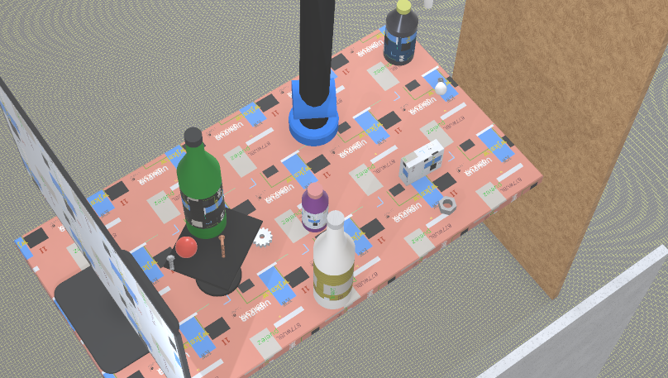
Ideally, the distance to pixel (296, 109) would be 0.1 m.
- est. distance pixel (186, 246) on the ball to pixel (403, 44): 0.69 m
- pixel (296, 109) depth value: 2.38 m
